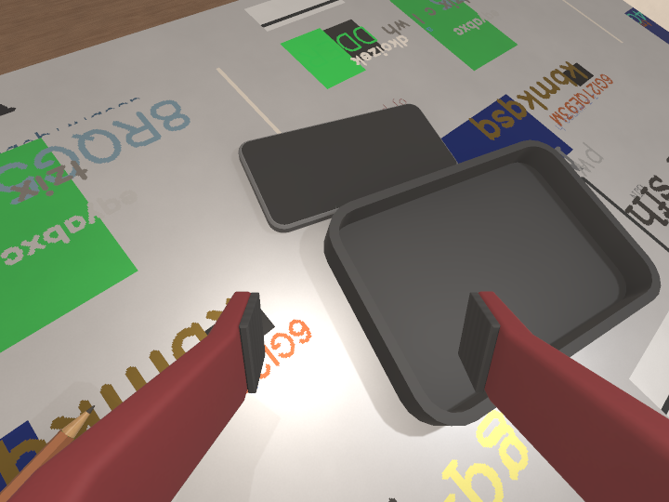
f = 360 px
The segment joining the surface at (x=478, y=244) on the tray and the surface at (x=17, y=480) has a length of 10.2 in.
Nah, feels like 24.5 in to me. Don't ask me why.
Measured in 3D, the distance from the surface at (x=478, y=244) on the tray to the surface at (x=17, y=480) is 10.2 in.
